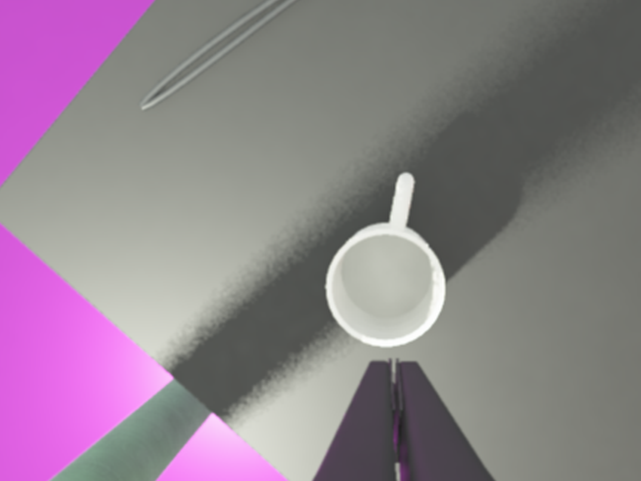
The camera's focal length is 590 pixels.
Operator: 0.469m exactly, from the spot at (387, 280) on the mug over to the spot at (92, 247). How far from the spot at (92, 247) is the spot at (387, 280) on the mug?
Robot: 0.469m
